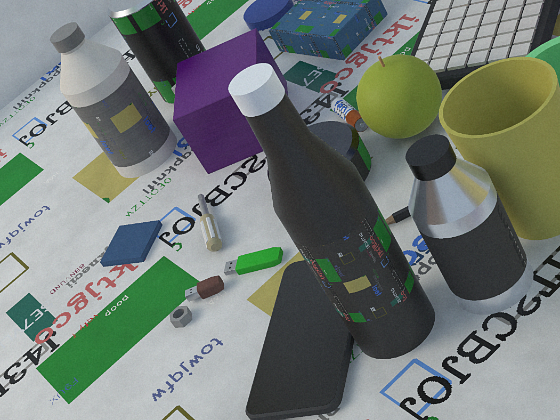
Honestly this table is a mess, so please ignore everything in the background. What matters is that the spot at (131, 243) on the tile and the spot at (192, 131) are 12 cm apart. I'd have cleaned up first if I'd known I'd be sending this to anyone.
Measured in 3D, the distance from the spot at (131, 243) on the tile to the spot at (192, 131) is 12 cm.
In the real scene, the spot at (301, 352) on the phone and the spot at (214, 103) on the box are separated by 30.1 cm, point to point.
